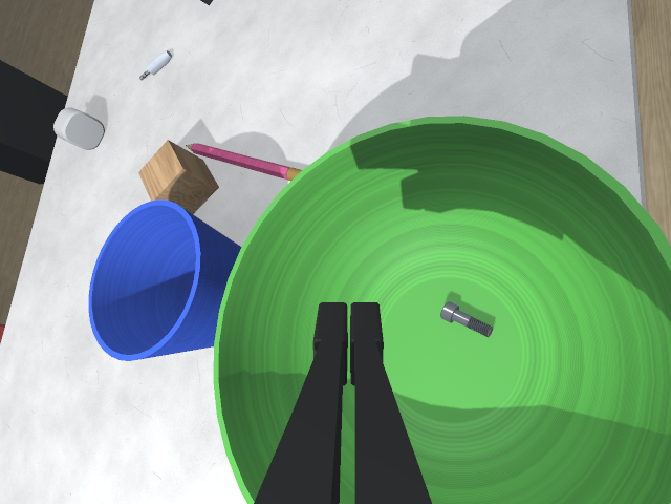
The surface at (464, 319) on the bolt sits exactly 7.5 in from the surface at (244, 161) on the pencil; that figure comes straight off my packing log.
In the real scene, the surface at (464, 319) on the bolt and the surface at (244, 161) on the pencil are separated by 7.5 in, point to point.
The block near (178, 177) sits 11.5 in from the camera.
